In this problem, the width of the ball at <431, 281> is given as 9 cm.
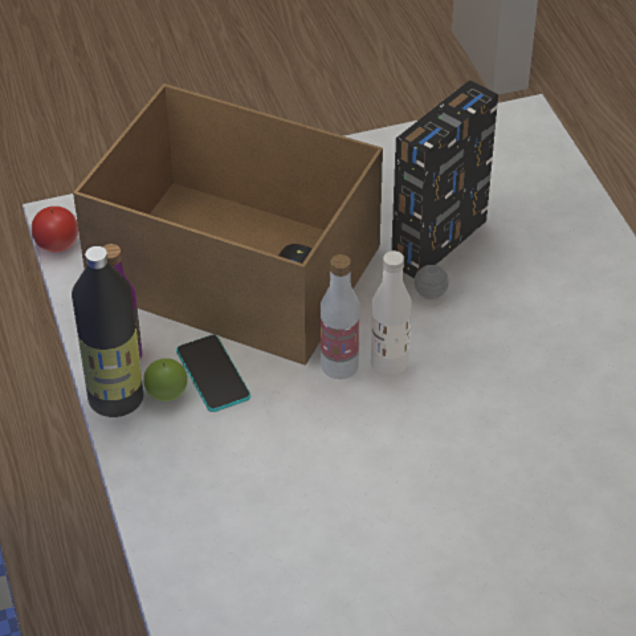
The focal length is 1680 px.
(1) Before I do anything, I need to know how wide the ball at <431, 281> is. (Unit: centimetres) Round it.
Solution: 9 cm
